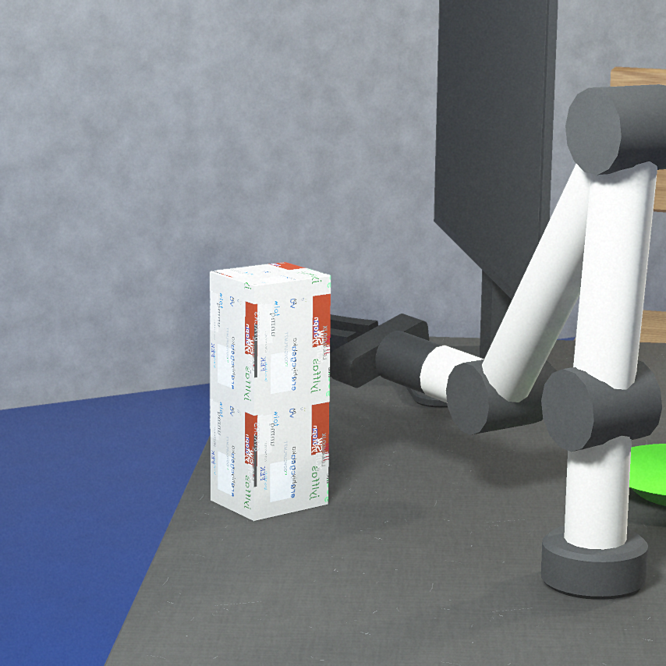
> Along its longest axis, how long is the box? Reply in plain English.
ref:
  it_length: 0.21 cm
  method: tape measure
I think there's been a mix-up: it looks like 0.21 m, not 0.21 cm.
